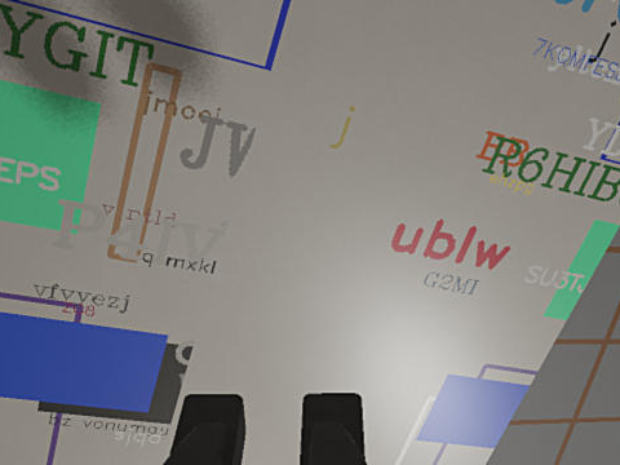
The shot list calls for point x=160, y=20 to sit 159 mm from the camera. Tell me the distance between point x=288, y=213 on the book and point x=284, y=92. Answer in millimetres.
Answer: about 26 mm
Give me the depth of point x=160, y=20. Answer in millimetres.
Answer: about 122 mm
